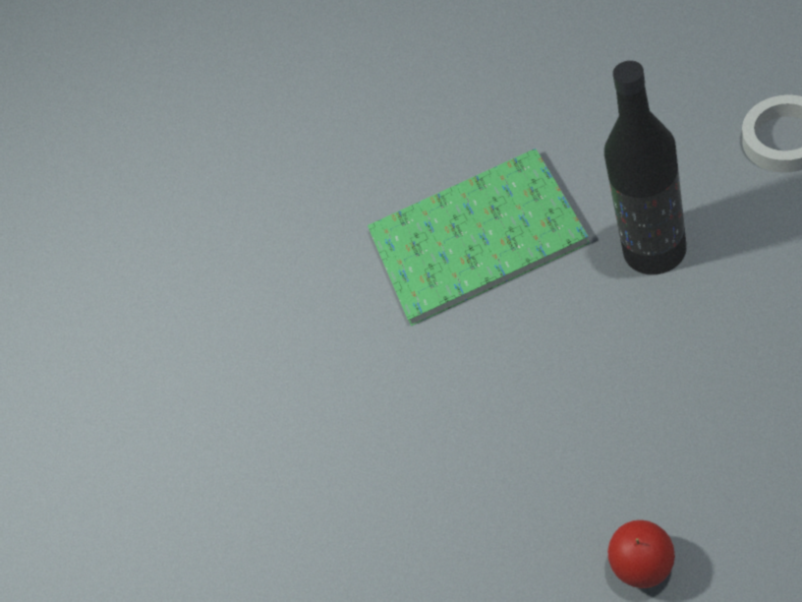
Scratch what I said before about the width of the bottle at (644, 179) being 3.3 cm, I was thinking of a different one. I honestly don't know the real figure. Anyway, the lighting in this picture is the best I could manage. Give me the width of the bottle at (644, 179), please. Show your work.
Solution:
Depth ≈ 112.9 cm
Opposite edges: (607, 174), (677, 161)
Size in pixels = √((677 − 607)² + (174 − 161)²) = 71 px
Focal length ≈ 1070 px
Actual size = depth × size in pixels ÷ focal length = 112.9 × 71 ÷ 1070 = 7.5 cm
